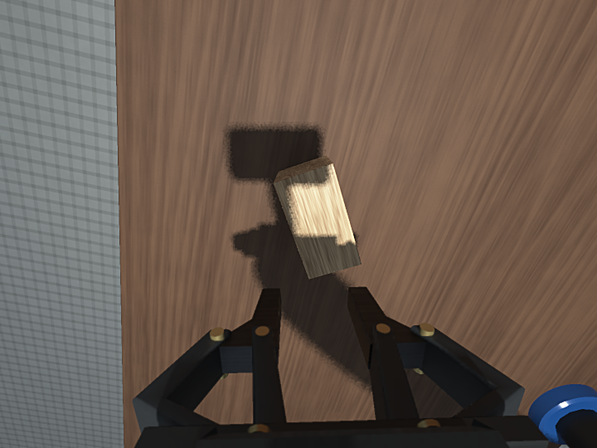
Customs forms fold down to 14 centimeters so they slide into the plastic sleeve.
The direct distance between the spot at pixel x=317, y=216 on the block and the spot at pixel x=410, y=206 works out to 10.8 centimeters.
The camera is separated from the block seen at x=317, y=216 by 20.2 centimeters.
